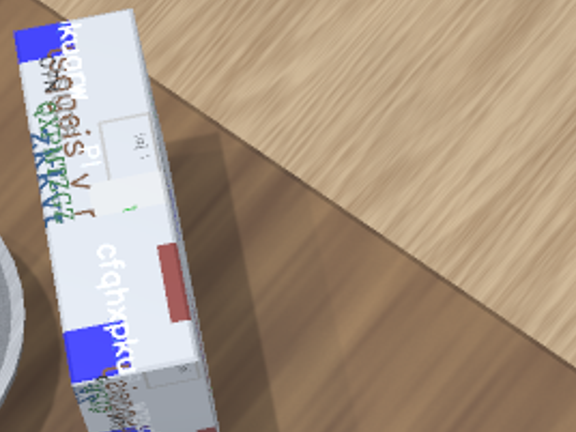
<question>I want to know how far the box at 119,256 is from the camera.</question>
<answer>556 millimetres</answer>
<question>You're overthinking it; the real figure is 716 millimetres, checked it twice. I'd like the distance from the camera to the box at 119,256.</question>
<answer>716 millimetres</answer>
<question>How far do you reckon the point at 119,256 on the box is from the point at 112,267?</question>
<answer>4 millimetres</answer>
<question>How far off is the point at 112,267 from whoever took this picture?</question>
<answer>715 millimetres</answer>
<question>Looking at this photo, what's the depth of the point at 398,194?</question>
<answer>1738 millimetres</answer>
